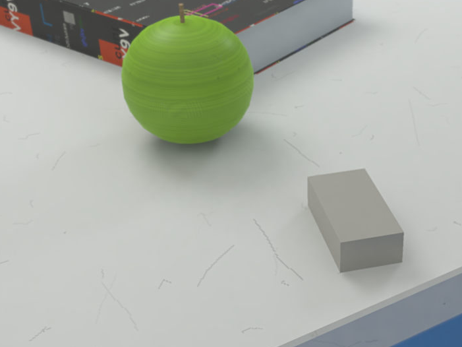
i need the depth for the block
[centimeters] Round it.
approximately 43 centimetres
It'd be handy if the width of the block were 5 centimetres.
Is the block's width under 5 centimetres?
yes
